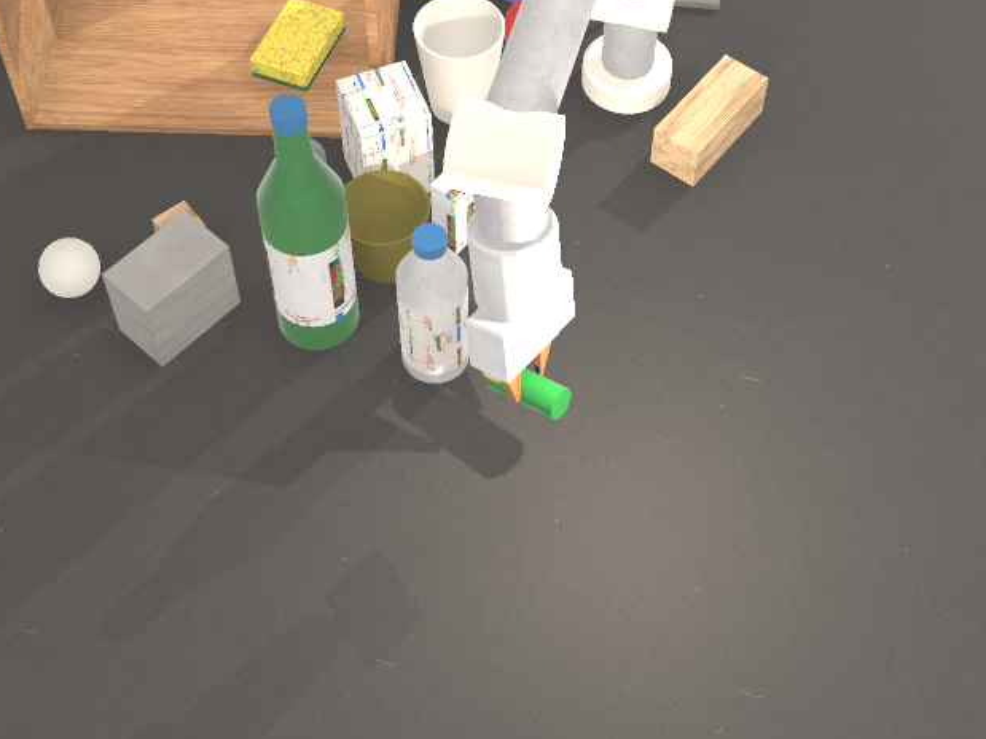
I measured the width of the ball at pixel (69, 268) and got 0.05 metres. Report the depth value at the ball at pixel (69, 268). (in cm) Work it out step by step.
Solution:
Physical span = 5.0 cm (given)
Endpoints: (48, 288), (89, 247)
Span in the image = sqrt((89 - 48)^2 + (288 - 247)^2) = 58 px
Focal length: about 1640 px
Distance = focal length * physical span / span in the image = 1640 * 5.0 / 58 = 141.4 cm
